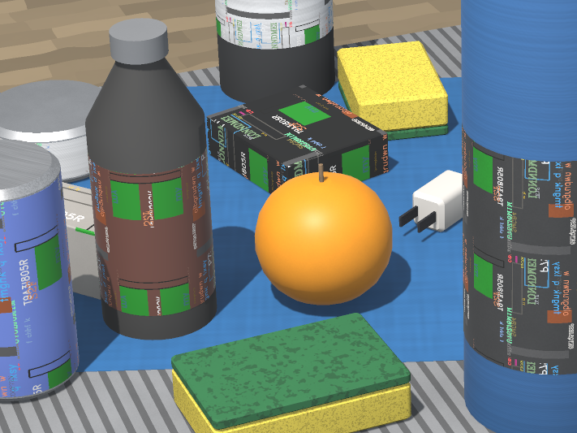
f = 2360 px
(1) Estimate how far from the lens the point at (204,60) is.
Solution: Approximately 307.8 centimetres
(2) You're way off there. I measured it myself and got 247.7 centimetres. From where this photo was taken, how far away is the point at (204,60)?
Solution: 247.7 centimetres
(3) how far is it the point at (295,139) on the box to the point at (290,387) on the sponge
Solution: Approximately 22.6 centimetres
